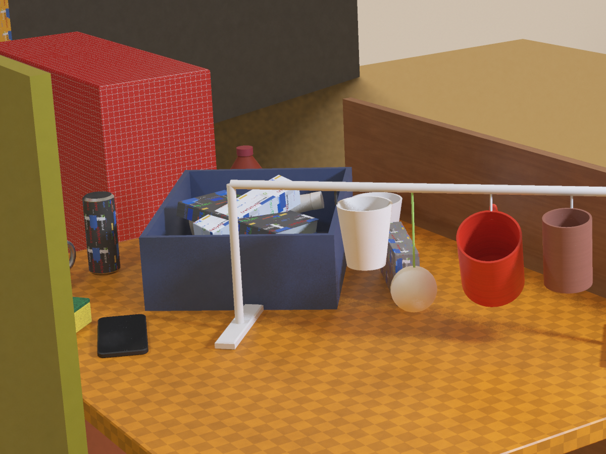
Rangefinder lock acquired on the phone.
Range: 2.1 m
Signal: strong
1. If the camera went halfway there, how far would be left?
That would be 1.05 m.
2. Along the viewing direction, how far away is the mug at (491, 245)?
The camera is 2.04 m from the mug at (491, 245).
